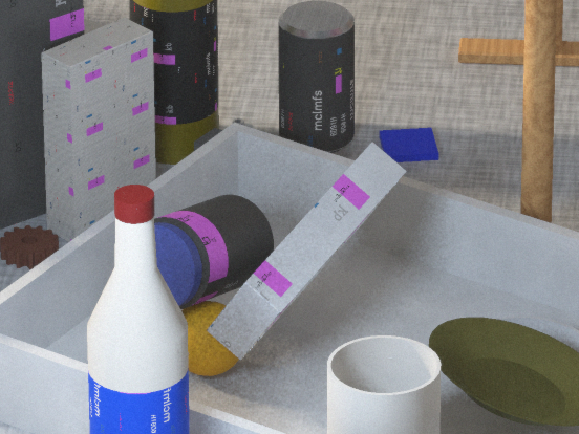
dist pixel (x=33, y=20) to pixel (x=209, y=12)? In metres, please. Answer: 0.19
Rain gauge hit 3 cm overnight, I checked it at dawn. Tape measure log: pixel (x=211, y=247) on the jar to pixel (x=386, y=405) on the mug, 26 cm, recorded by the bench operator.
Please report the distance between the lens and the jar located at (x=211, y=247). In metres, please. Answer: 4.16
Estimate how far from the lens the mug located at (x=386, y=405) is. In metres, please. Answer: 3.98
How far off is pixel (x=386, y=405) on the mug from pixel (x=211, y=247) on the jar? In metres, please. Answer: 0.26
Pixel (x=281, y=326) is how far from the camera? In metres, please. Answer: 4.28
